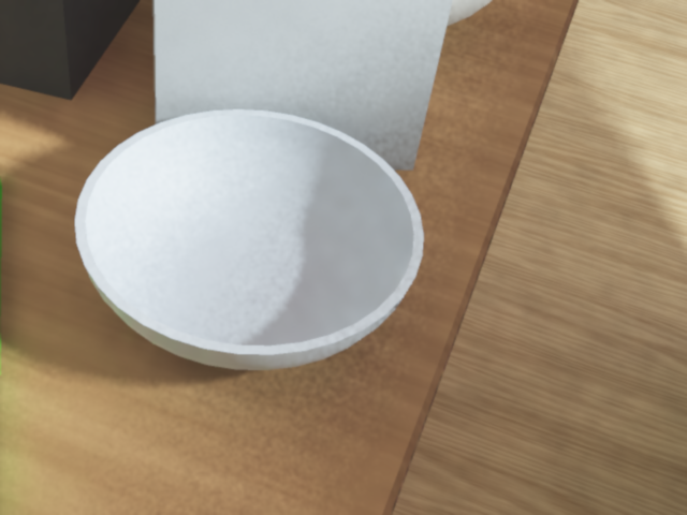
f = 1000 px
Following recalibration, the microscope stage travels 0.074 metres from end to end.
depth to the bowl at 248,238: 0.338 metres.
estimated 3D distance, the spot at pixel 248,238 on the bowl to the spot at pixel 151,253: 0.033 metres.
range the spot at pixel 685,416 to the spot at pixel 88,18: 0.929 metres.
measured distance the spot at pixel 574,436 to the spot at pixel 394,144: 0.795 metres.
